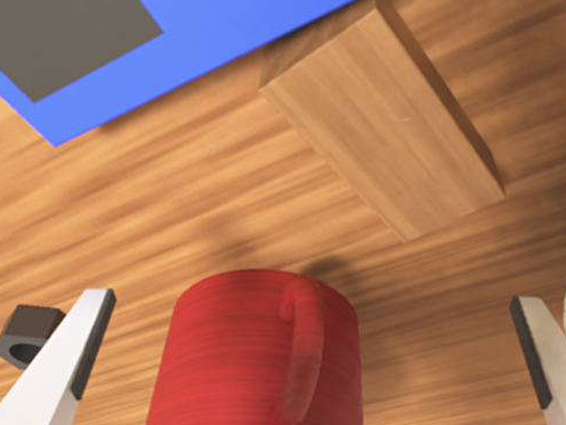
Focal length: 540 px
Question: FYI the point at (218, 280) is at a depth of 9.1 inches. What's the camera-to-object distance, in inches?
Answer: 9.1 inches

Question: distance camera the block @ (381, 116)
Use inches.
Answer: 5.7 inches

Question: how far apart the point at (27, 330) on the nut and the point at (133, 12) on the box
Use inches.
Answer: 6.9 inches

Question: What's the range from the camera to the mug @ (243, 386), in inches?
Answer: 7.6 inches

